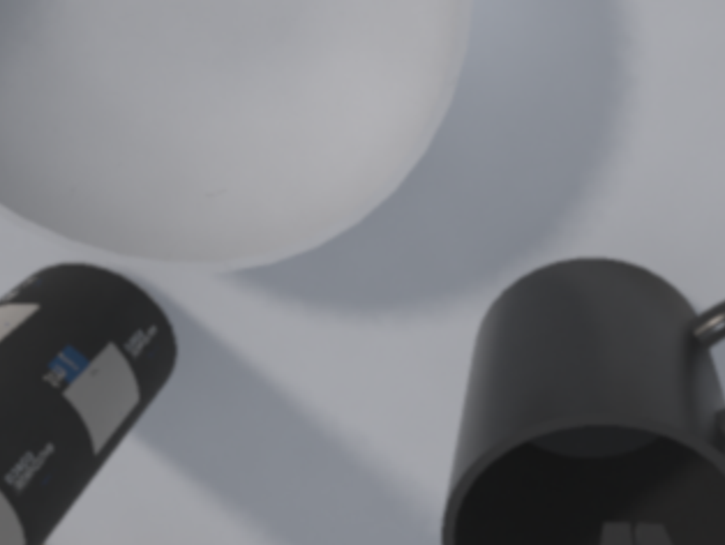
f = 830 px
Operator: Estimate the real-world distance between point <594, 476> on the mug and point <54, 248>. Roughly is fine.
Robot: 7 inches.
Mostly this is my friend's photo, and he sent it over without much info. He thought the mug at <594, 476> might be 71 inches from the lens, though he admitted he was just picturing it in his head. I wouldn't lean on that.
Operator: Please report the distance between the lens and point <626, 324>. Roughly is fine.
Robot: 8 inches.
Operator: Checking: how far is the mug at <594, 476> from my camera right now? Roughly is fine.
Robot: 10 inches.
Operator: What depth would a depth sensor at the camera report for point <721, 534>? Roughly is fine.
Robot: 8 inches.
